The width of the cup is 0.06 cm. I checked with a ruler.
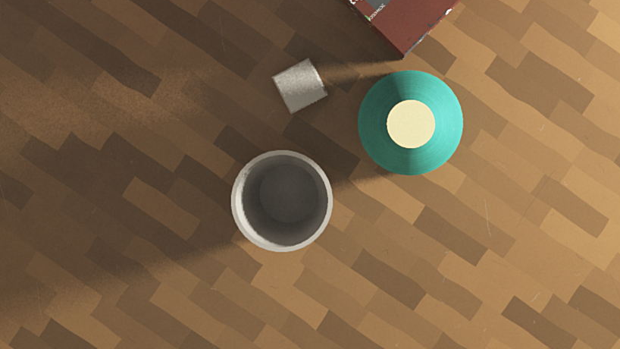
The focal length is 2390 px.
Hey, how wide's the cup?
0.06 cm can't be right. It looks like about 0.06 m.
